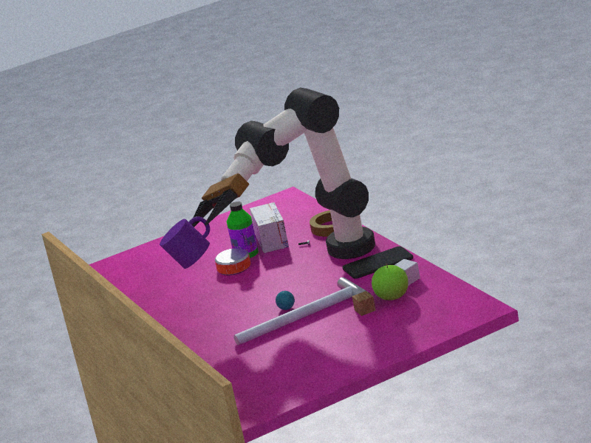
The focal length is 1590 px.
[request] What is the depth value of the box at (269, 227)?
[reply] 3.93 meters
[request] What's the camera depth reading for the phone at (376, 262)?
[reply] 3.77 meters
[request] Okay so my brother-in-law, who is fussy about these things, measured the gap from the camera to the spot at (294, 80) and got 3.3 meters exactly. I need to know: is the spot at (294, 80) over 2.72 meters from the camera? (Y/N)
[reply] Y
